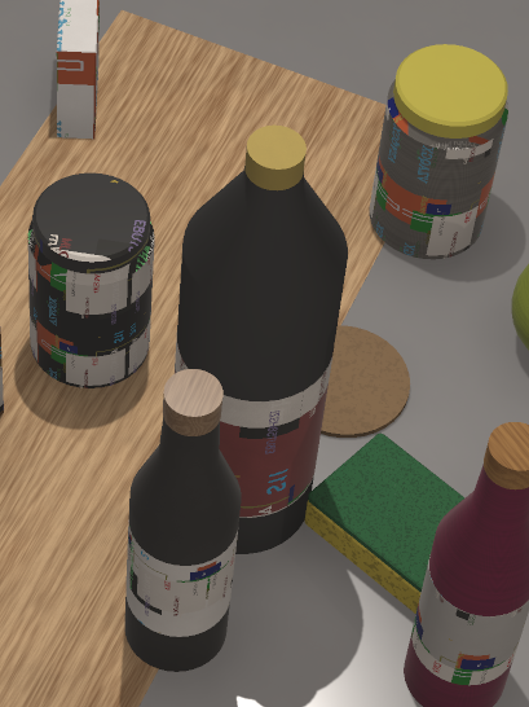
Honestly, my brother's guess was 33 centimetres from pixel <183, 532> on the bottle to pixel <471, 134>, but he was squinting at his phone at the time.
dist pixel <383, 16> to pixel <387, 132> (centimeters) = 22.8
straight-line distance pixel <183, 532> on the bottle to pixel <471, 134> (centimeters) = 36.3
